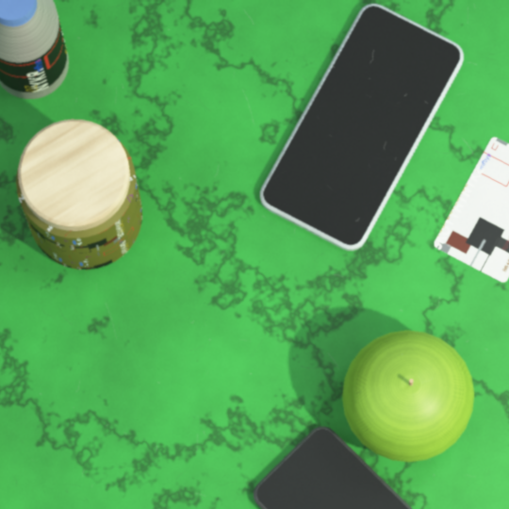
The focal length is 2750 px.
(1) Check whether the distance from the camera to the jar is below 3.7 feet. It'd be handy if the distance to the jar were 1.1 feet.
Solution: no
